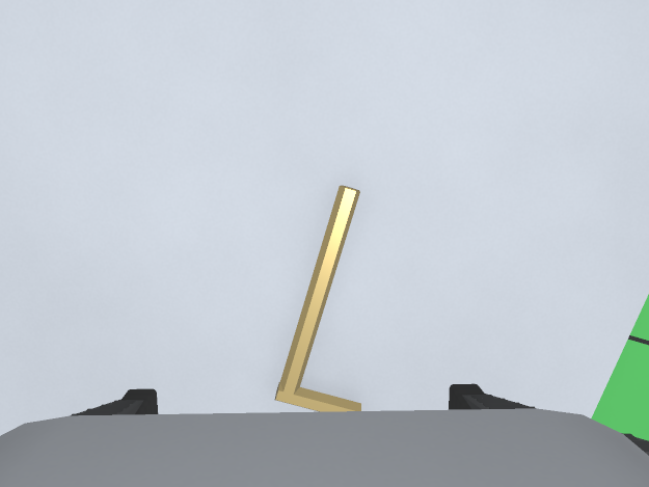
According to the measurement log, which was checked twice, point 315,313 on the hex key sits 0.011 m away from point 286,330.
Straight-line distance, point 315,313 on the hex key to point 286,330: 0.011 m.
